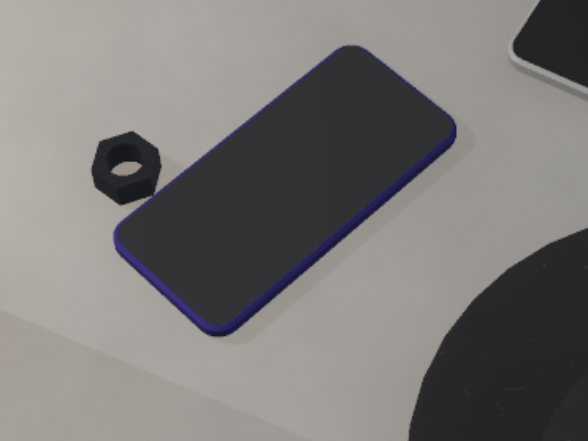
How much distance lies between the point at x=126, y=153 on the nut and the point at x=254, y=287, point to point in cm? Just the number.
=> 8.8
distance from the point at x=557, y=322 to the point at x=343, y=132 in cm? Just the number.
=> 12.8
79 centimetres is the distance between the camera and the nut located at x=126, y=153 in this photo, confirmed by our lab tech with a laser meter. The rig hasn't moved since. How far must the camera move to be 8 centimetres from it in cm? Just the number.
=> 71
